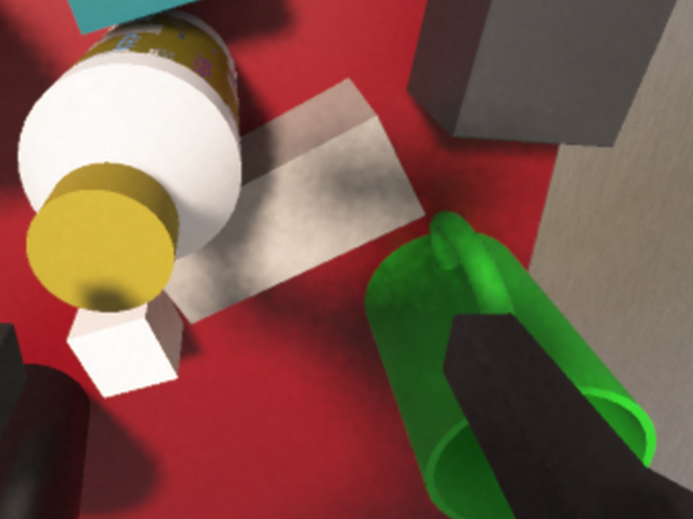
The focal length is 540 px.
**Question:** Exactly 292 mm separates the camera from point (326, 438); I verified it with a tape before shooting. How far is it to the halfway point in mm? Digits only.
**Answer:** 146

